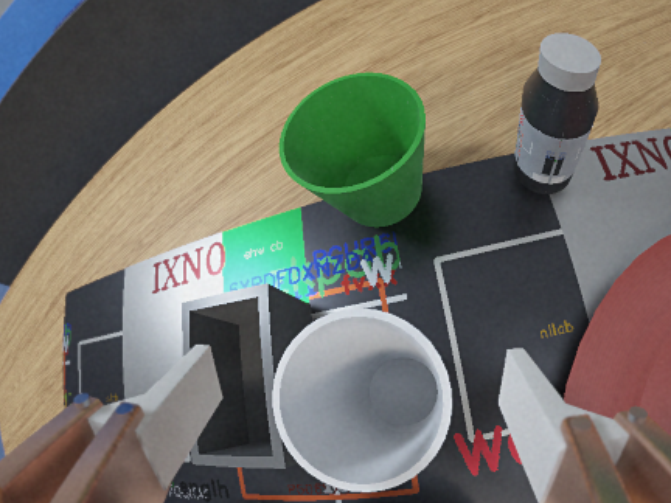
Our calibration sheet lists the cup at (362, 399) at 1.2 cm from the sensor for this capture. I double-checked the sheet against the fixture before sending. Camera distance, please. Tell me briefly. 1.2 cm can't be right. It looks like about 20.3 cm.
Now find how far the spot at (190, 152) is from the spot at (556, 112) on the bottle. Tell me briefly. Estimated: 33.1 cm.
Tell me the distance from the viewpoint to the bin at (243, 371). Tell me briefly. About 25.1 cm from the camera.
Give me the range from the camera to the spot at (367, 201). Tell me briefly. Looks like 19.8 cm.
